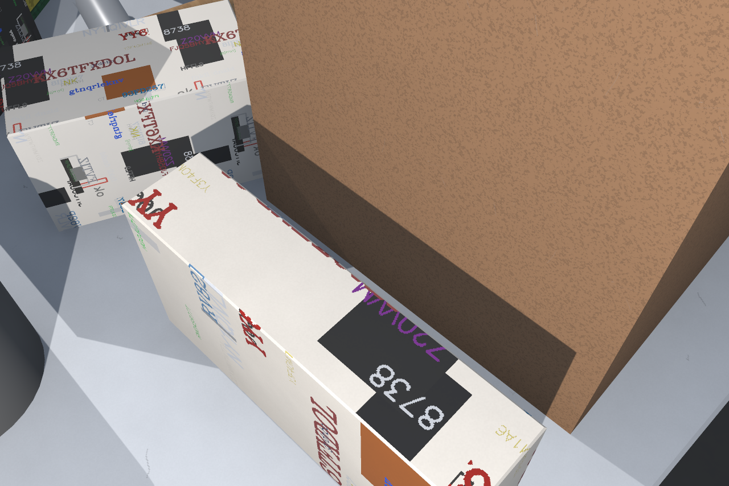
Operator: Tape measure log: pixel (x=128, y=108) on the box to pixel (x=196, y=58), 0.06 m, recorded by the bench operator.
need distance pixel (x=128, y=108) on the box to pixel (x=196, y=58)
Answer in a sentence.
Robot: It comes to 0.06 m.
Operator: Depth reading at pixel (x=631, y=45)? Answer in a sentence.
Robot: It's 0.249 m away.
